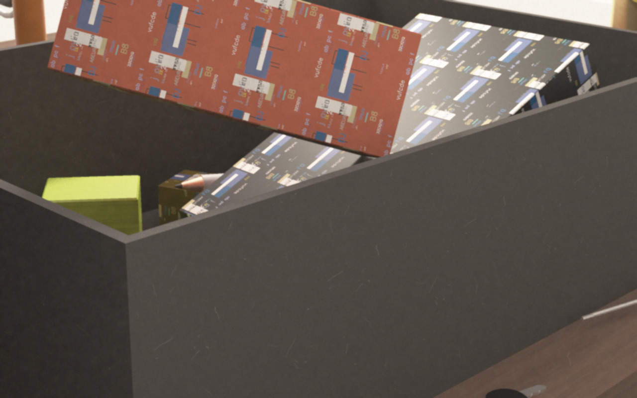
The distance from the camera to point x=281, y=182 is 0.907 m.
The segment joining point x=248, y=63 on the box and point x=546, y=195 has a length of 0.221 m.
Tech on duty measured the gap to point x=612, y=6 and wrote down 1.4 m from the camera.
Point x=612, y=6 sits 1.4 m from the camera.
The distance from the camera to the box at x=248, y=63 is 0.777 m.
